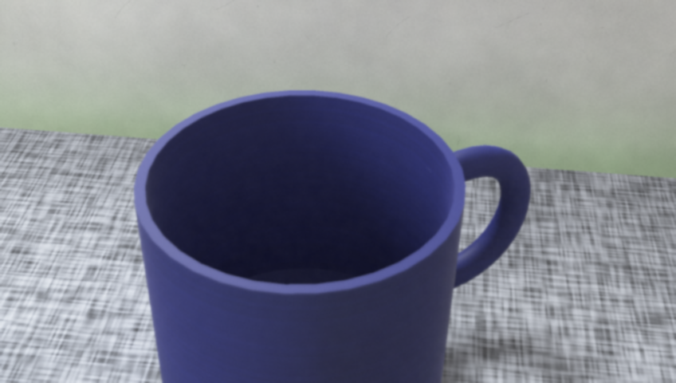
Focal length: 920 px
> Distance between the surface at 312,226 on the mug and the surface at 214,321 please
They're about 9.4 cm apart.
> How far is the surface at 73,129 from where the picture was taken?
About 45.5 cm.
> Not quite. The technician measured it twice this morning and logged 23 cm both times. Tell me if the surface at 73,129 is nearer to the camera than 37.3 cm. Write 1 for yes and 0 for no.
1
